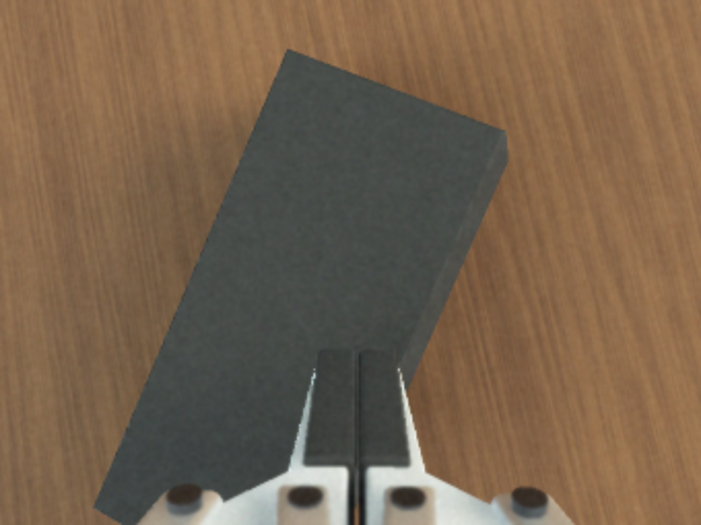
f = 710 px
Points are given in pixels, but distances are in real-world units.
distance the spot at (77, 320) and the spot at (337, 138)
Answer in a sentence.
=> I get 106 millimetres.
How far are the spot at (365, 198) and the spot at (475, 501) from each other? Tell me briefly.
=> Close to 77 millimetres.
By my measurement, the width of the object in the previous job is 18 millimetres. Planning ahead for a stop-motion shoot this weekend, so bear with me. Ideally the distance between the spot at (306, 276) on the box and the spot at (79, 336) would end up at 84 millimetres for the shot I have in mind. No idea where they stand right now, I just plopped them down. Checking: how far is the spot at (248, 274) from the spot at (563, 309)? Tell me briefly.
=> Somewhere around 80 millimetres.
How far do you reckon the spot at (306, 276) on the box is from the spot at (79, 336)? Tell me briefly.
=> Just about 91 millimetres.
